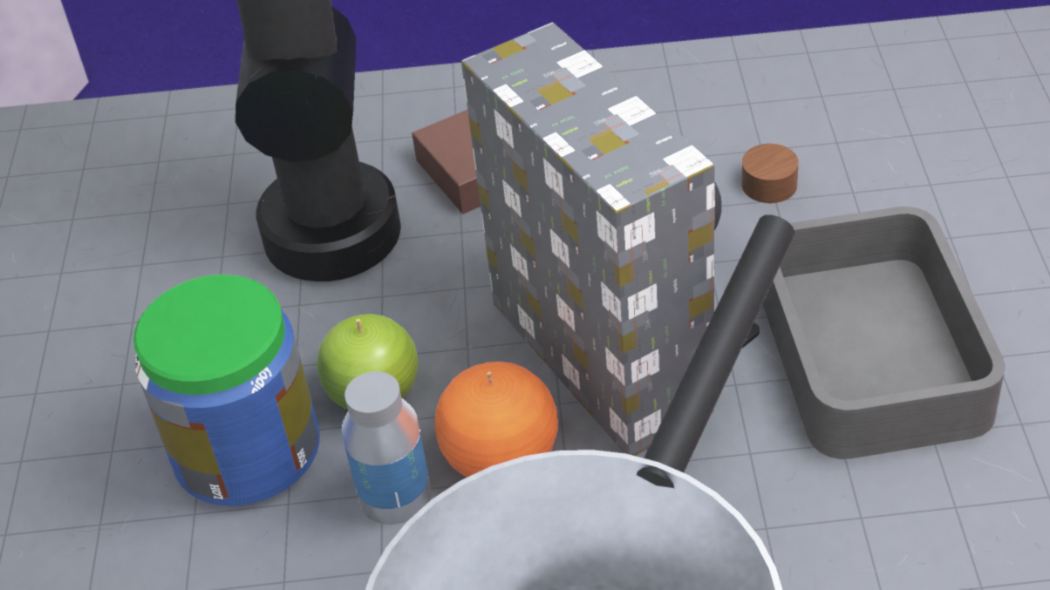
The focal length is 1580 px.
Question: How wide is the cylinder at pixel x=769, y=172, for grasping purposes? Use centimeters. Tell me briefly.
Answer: Around 3.8 cm, I'd say.

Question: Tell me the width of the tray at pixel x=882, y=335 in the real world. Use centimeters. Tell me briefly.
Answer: I'd say 12.3 cm.

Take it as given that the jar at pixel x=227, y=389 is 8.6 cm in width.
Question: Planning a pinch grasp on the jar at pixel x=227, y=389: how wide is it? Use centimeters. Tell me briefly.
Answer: 8.6 cm wide.

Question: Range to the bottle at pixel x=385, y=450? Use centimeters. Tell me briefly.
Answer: The camera is 87.3 cm from the bottle at pixel x=385, y=450.

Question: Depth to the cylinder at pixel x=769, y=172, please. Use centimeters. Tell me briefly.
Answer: That's 109.5 cm.

